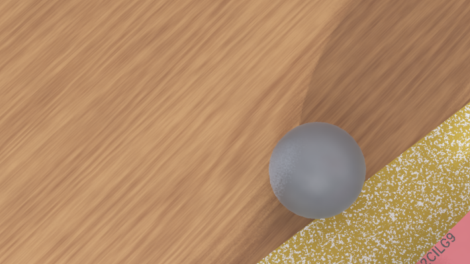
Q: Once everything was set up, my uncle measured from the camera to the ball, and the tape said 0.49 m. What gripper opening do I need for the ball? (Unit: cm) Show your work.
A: Depth = 49.0 cm (your figure)
Edges: (269, 170), (365, 170)
Size in pixels = 365 − 269 = 96 px
Focal length ≈ 860 px
Actual size = depth × size in pixels / focal length = 49.0 × 96 / 860 = 5.5 cm
